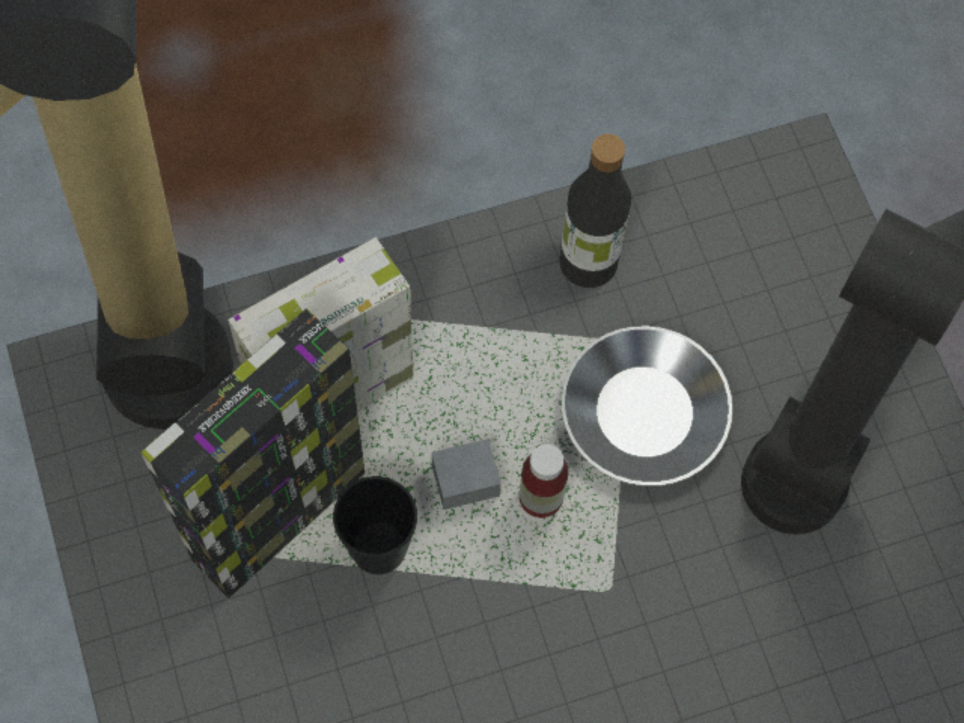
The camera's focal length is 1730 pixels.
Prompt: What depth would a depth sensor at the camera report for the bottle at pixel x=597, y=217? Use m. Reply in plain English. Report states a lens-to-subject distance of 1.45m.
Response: The stated value is 1.45m.

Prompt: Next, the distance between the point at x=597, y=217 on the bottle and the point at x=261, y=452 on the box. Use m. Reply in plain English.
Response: It comes to 0.37m.

